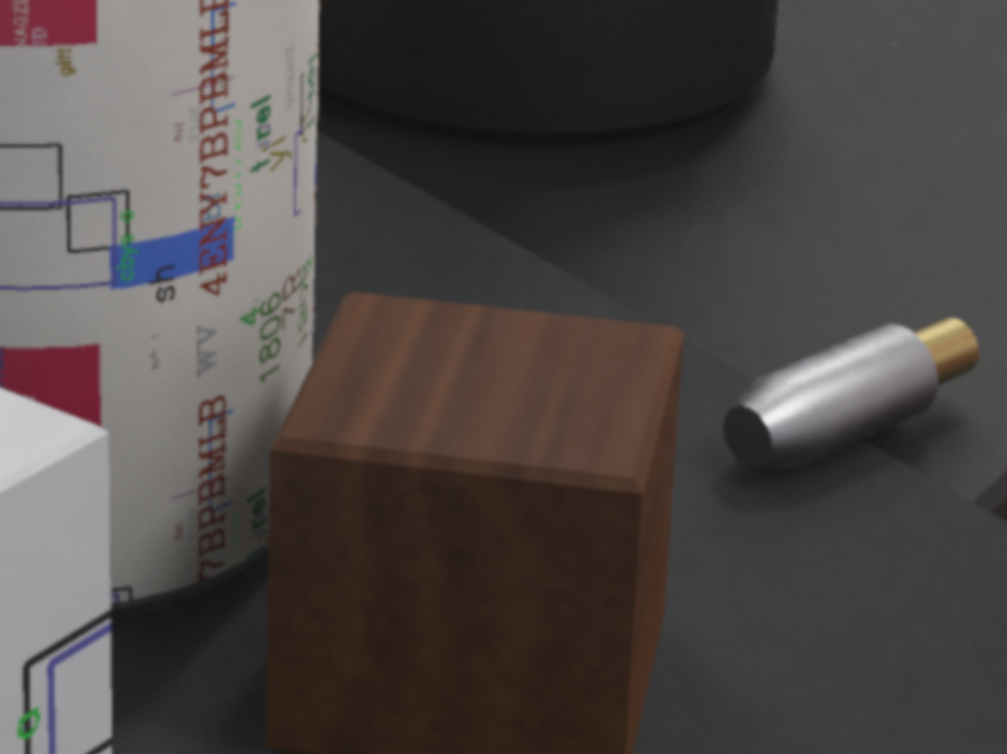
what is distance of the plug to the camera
46.3 cm
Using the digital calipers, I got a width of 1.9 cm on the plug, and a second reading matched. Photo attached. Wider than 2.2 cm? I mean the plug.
nope
